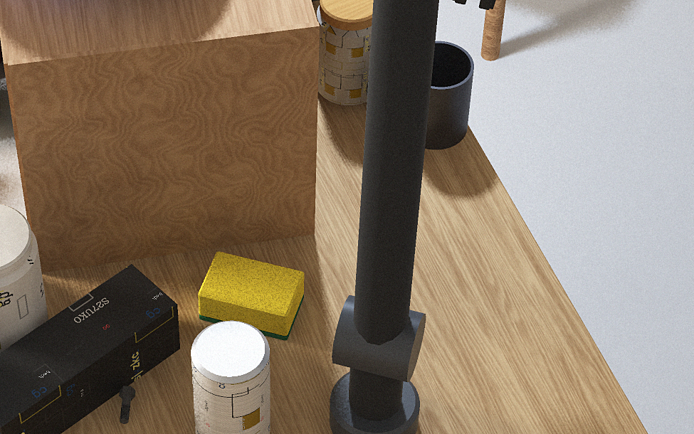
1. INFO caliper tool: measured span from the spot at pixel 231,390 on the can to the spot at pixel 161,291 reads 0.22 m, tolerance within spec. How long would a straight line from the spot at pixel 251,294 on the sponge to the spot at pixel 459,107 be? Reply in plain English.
0.42 m
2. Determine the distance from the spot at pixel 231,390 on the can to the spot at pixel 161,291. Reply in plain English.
Straight line: 0.22 m.
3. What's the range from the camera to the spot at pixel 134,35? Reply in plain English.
Depth: 2.2 m.
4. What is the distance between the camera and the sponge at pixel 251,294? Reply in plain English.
The camera is 2.37 m from the sponge at pixel 251,294.
